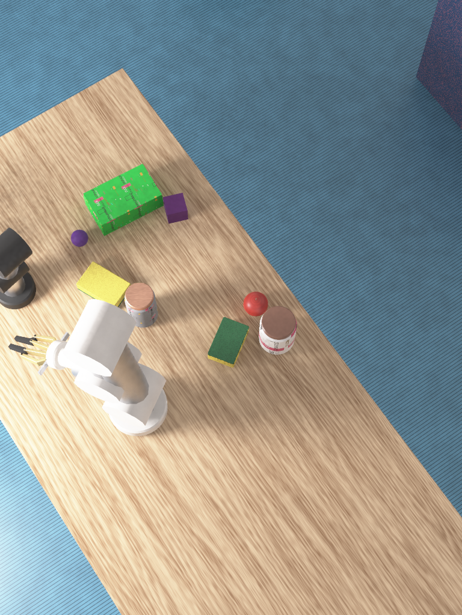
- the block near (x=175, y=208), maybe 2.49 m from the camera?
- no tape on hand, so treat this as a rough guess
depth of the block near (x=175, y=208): 2.63 m
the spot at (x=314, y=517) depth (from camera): 2.4 m
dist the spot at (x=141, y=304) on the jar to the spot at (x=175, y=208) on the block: 0.3 m
